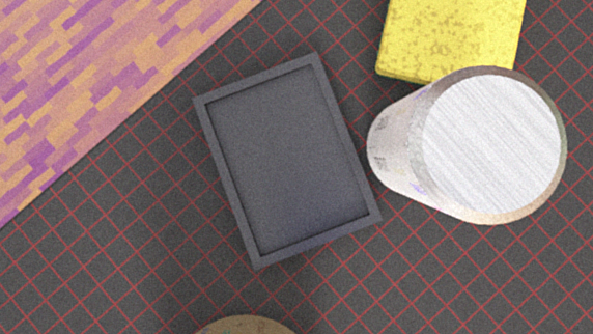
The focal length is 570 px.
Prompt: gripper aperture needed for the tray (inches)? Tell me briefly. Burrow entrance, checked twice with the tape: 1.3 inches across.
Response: That'd be about 2.9 inches.

